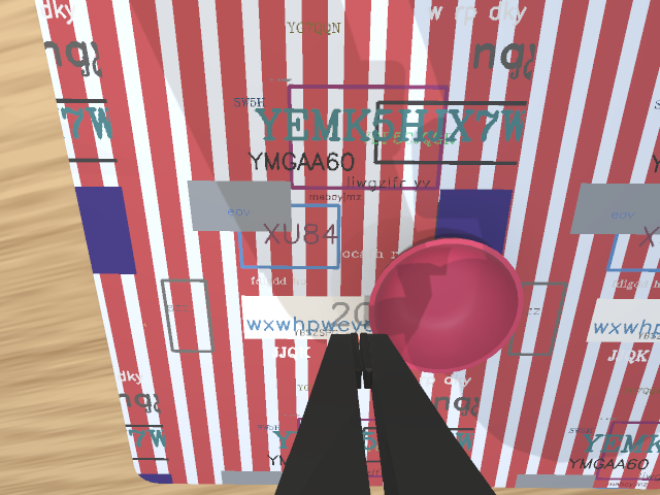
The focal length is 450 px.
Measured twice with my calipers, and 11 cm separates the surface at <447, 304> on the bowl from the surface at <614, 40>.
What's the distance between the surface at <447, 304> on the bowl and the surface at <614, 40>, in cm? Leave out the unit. 11
